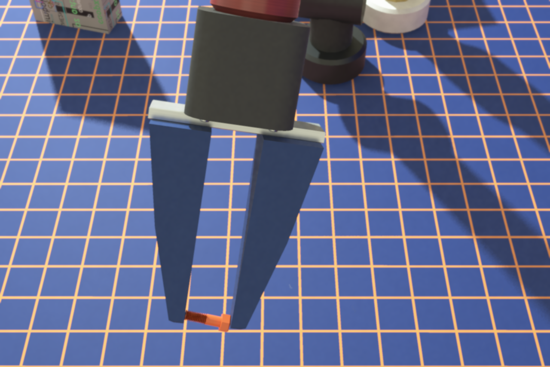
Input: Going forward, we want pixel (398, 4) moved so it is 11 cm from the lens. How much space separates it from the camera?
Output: 84.2 cm.
